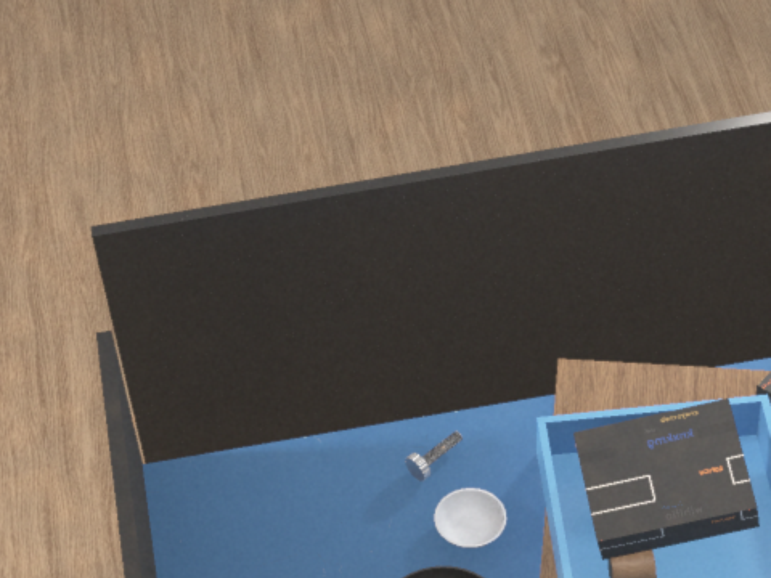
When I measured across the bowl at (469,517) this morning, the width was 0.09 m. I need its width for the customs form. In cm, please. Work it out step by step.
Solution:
Real span = 9.0 cm (given)
No estimate is needed, so the answer is 9.0 cm.
